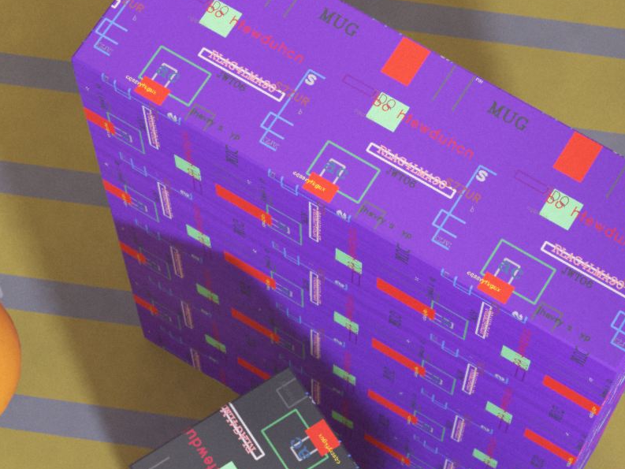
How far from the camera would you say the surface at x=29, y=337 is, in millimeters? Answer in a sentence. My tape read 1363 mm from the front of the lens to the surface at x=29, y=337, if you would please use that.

Along the camera's viewing axis, the surface at x=29, y=337 is 1363 millimeters out.

